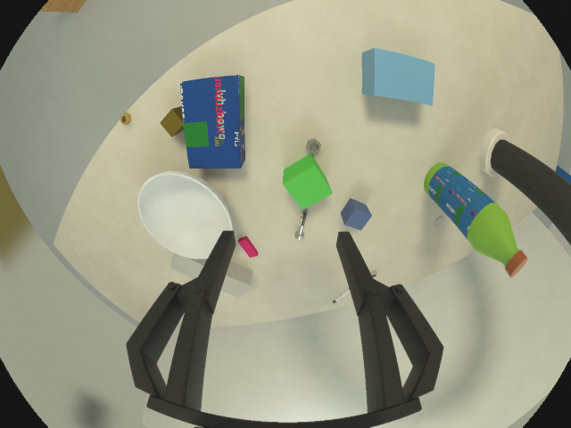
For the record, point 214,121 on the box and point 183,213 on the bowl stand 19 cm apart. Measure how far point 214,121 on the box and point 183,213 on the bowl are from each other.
19 cm
